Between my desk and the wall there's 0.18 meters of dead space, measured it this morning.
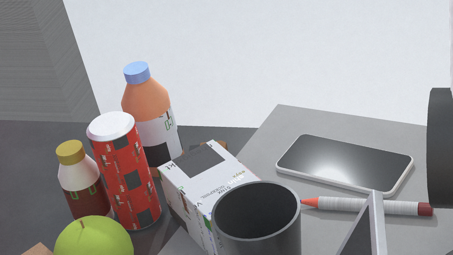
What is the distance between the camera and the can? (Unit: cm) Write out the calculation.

True span ≈ 5.2 cm
Edges: (101, 178), (147, 163)
Span in pixels = sqrt((147 - 101)^2 + (178 - 163)^2) = 48 px
Focal length ≈ 820 px
Distance = focal length * true span / span in pixels = 820 * 5.2 / 48 = 88.8 cm
